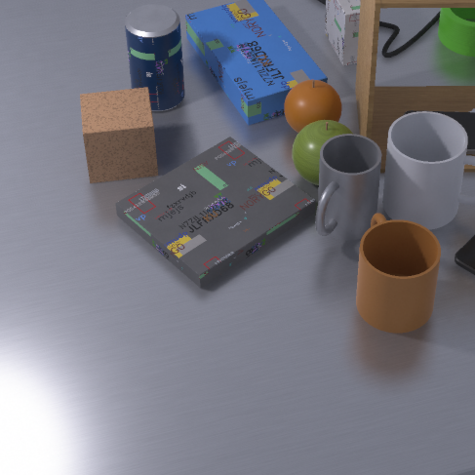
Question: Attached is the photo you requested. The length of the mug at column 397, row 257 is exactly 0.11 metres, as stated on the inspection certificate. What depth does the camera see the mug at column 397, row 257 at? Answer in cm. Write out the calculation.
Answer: Real size = 11.0 cm (as stated)
Edge pixels: (389, 332), (404, 221)
Apparent size = √((404 - 389)² + (332 - 221)²) = 112 px
Focal length ≈ 1170 px
Depth = focal length × real size / apparent size = 1170 × 11.0 / 112 = 114.9 cm
